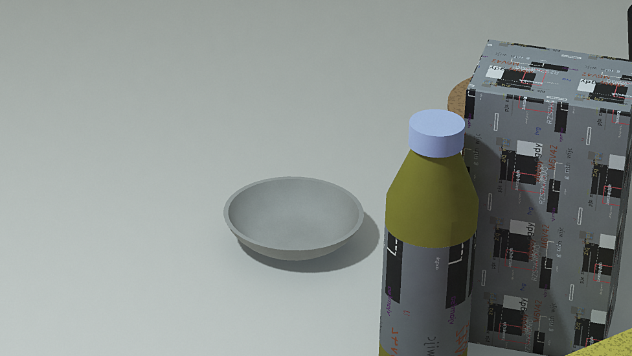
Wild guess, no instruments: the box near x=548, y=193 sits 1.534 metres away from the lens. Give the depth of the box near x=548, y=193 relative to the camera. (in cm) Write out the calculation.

Real span ≈ 8.5 cm
Edges: (477, 192), (626, 211)
Span in the image = √((626 − 477)² + (211 − 192)²) = 150 px
Focal length ≈ 1970 px
Depth = focal length × real span ÷ span in the image = 1970 × 8.5 ÷ 150 = 111.6 cm
